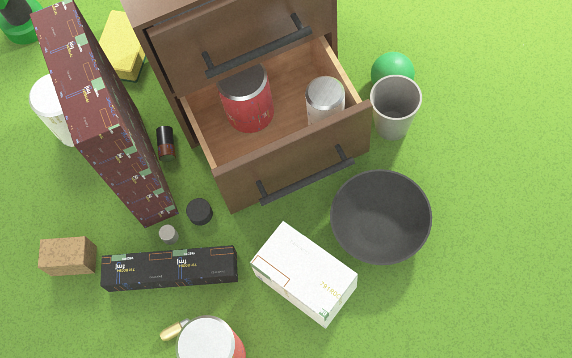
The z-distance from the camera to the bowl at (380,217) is 0.985 m.
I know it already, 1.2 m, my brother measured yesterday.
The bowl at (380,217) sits 1.2 m from the camera.
